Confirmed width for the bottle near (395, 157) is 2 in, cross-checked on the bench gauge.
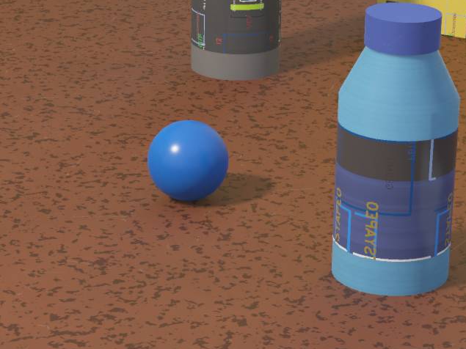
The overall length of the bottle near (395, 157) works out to 5 in.
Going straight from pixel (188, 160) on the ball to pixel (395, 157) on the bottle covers 5 in.
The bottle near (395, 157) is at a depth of 28 in.
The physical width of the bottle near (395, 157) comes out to 2 in.
